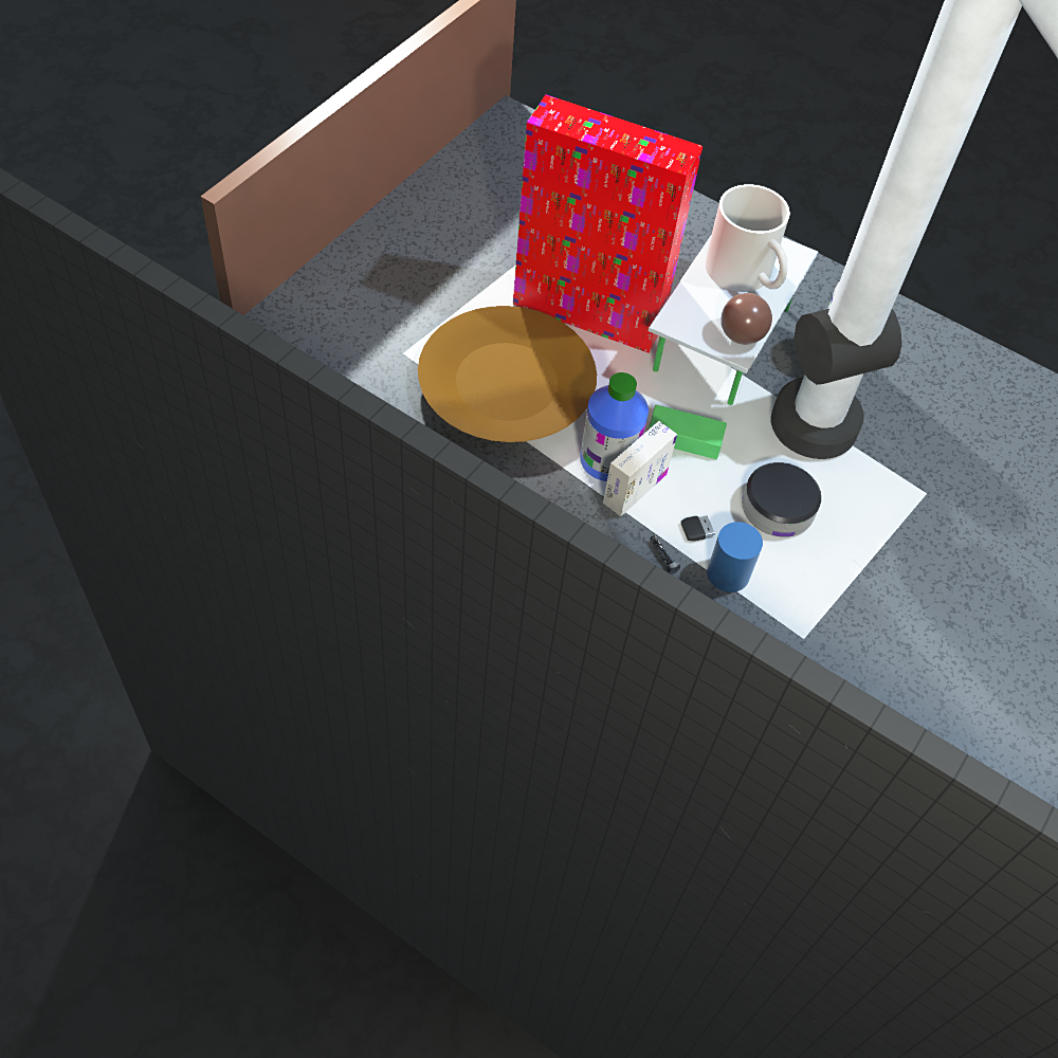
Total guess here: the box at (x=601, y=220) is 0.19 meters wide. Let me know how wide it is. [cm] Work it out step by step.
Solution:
Distance from the camera ≈ 146.7 cm
Edges: (521, 201), (679, 248)
Size in the image = √((679 − 521)² + (248 − 201)²) = 165 px
Focal length ≈ 1280 px
Actual size = distance from the camera × size in the image / focal length = 146.7 × 165 / 1280 = 18.9 cm
